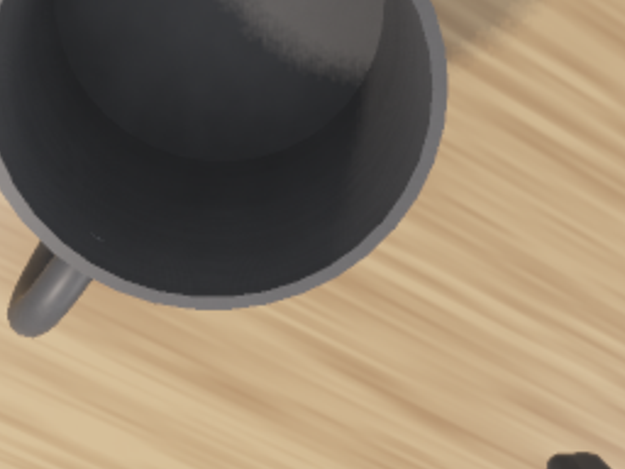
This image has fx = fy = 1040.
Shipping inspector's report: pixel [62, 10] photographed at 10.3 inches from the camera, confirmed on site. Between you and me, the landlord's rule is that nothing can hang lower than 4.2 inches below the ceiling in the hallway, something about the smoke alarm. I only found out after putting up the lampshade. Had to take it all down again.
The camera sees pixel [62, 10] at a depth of 10.3 inches.
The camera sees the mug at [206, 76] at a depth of 10.7 inches.
